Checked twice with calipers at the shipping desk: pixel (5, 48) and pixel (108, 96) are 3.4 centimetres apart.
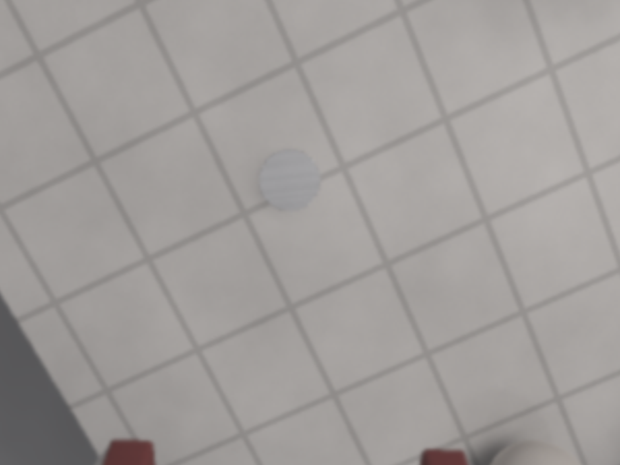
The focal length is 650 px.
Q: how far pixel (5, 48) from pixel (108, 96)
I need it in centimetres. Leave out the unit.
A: 3.4
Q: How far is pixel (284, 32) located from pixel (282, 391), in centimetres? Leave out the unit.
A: 12
